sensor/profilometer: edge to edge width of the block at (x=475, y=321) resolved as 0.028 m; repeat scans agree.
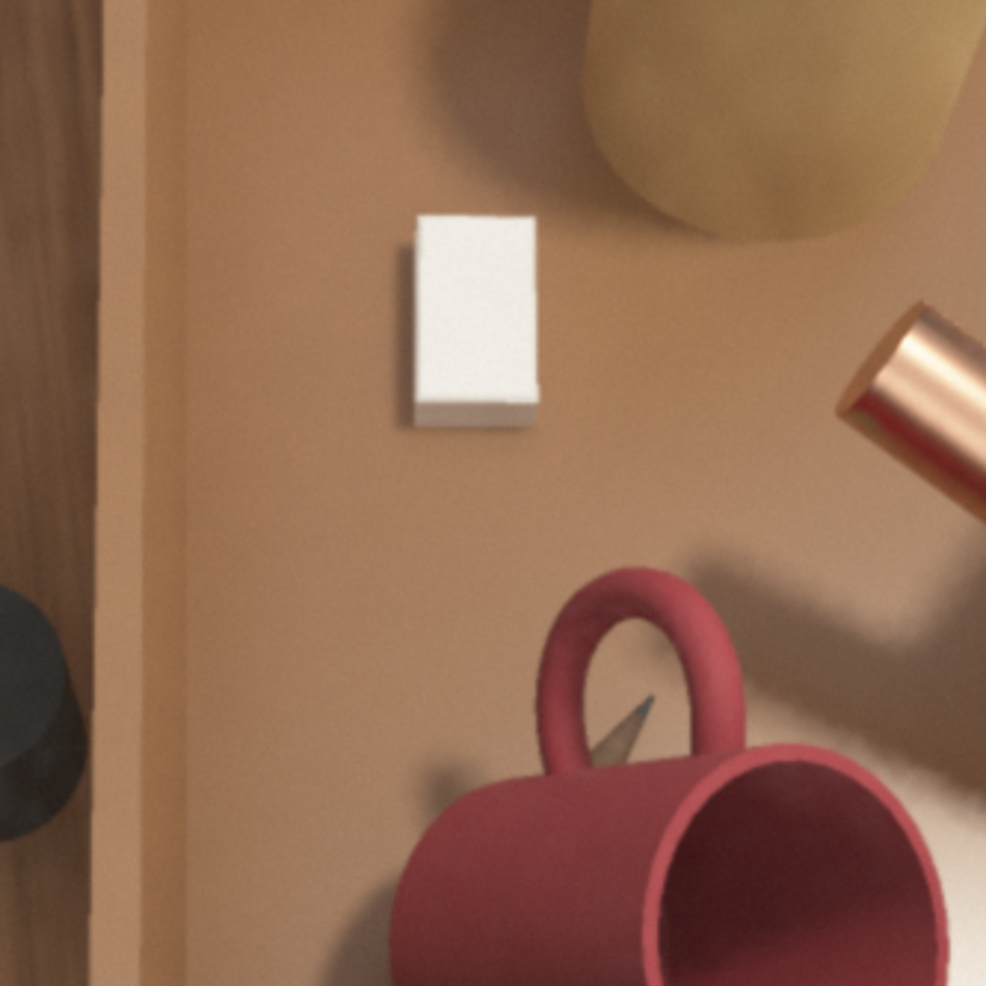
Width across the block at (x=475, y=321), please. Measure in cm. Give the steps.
Actual span ≈ 2.8 cm (from the question)
Answer: 2.8 cm
